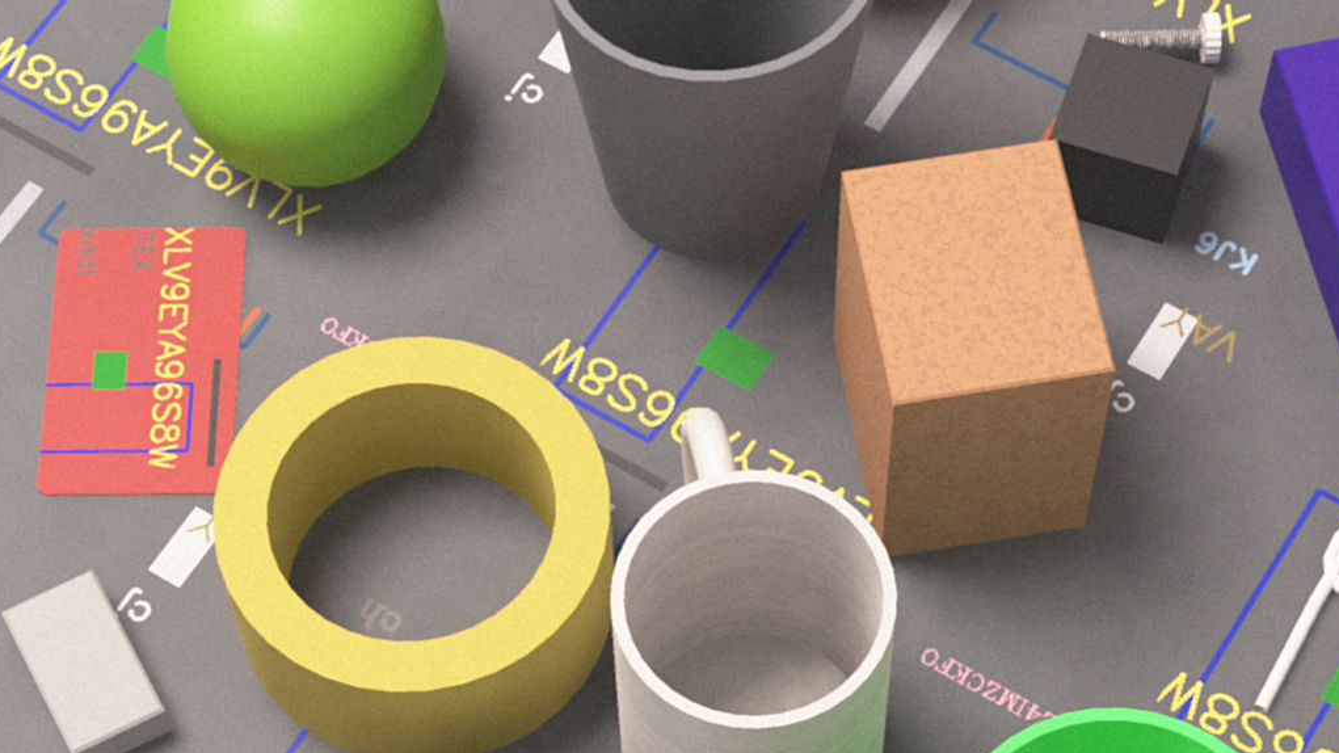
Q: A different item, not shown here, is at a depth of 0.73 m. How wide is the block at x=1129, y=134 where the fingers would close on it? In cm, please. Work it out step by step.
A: Distance ≈ 97.4 cm
Opposite edges: (1056, 118), (1192, 158)
Size in the image = √((1192 − 1056)² + (158 − 118)²) = 142 px
Focal length ≈ 3520 px
Physical size = distance × size in the image ÷ focal length = 97.4 × 142 ÷ 3520 = 3.9 cm
